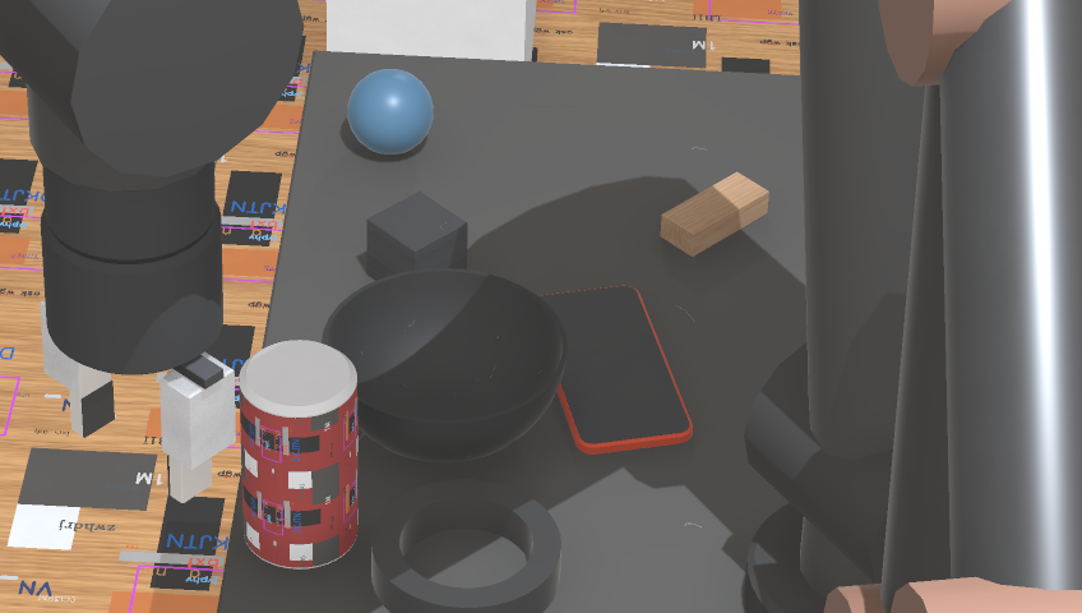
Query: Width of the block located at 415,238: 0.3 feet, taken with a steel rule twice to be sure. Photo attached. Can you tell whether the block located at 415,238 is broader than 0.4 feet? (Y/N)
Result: N.
